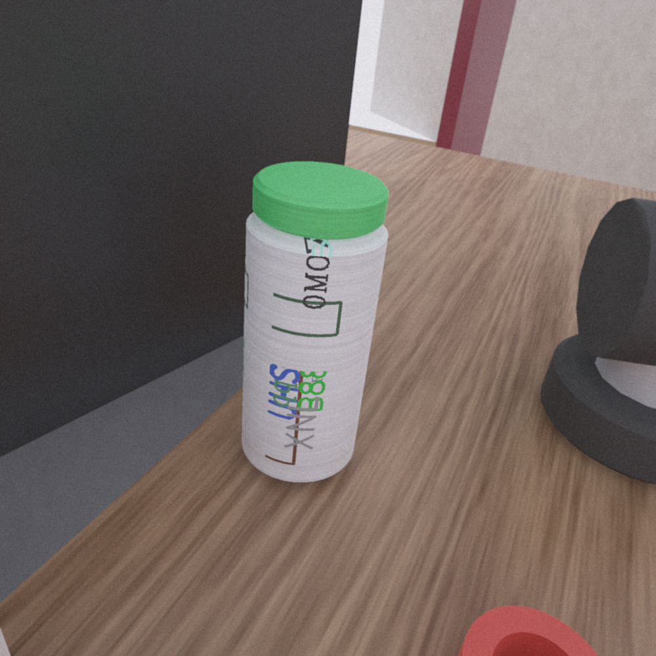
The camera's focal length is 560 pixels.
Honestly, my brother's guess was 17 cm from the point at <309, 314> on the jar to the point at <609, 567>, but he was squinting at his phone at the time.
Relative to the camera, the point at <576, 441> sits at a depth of 32 cm.
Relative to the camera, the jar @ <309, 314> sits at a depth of 23 cm.
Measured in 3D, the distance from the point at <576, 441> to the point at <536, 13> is 391 cm.
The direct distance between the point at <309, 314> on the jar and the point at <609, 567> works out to 18 cm.
